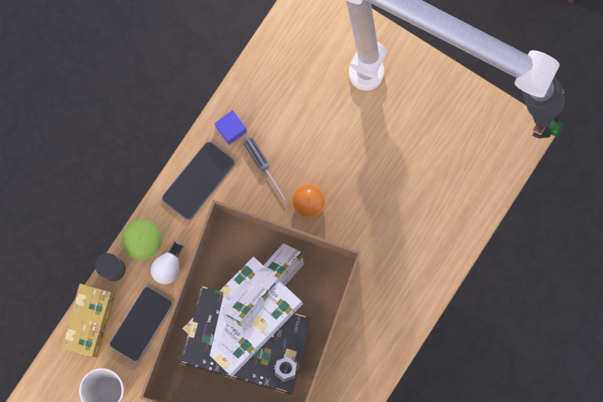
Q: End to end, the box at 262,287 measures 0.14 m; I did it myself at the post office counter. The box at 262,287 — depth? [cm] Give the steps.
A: Actual span = 14.0 cm (from the question)
Edges: (230, 325), (296, 249)
Span in the image = sqrt((296 - 230)^2 + (325 - 249)^2) = 101 px
Focal length: about 1360 px
Distance from the camera = focal length * actual span / span in the image = 1360 * 14.0 / 101 = 188.5 cm
